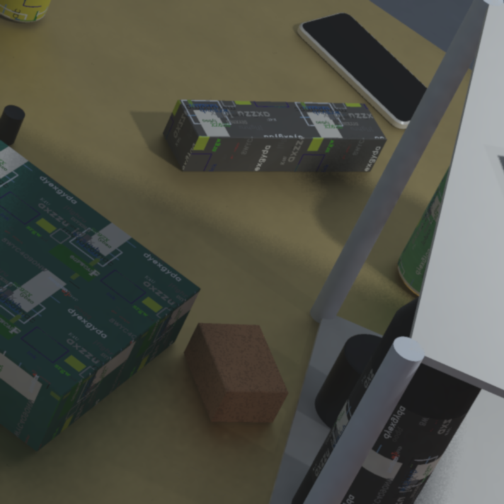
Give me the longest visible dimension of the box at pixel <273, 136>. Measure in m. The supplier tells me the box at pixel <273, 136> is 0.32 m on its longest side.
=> 0.32
